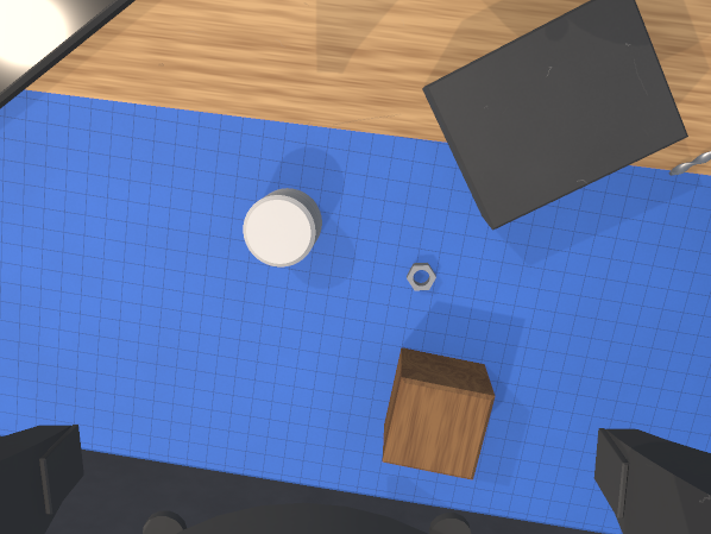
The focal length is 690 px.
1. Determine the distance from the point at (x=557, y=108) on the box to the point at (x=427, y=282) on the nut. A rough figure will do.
Around 8 cm, point to point.
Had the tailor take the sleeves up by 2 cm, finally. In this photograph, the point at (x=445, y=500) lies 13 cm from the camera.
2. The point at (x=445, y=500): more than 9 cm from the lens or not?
yes
